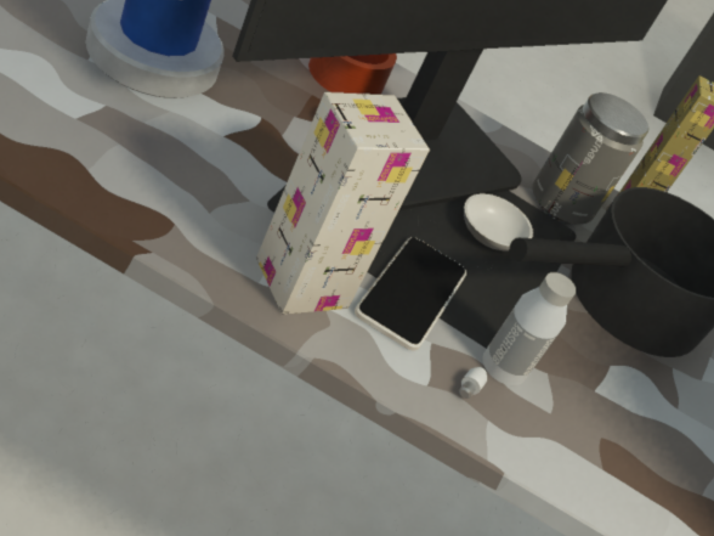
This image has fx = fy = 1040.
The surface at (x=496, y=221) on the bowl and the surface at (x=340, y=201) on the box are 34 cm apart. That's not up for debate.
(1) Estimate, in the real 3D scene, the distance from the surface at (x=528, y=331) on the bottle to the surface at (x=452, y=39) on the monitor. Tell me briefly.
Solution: It comes to 32.9 cm.
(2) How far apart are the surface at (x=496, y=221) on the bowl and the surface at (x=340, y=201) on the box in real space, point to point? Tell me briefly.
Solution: You said it's 34 cm.
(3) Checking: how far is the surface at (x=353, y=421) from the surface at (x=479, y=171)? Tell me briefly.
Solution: It comes to 62.5 cm.
